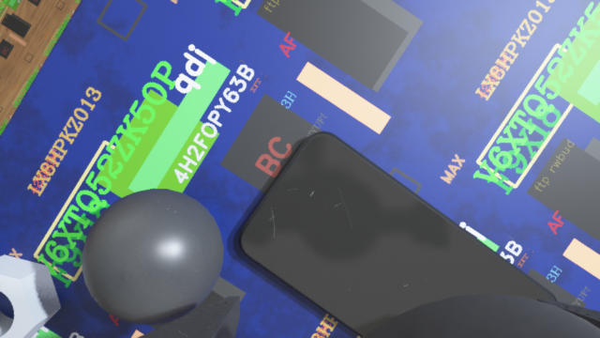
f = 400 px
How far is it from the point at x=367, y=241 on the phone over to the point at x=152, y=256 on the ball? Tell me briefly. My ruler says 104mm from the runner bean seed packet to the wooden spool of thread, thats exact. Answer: My estimate is 99mm.
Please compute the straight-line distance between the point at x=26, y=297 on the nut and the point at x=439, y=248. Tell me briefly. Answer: Roughly 194mm in a straight line.
